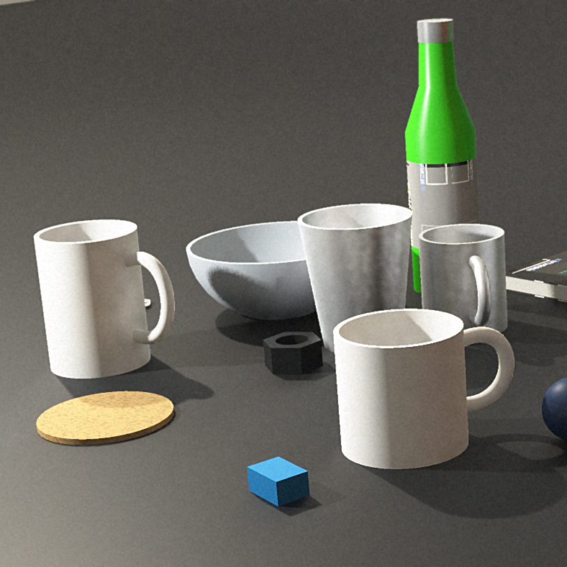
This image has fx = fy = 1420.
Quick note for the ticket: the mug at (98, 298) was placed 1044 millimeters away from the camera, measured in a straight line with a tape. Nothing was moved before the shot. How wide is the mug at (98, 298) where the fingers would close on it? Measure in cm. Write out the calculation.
Distance from the camera ~ 104.4 cm (your figure)
Edge pixels: (43, 305), (172, 289)
Apparent size = sqrt((172 - 43)**2 + (305 - 289)**2) = 130 px
Actual size = distance from the camera * apparent size / focal length = 104.4 * 130 / 1420 = 9.6 cm
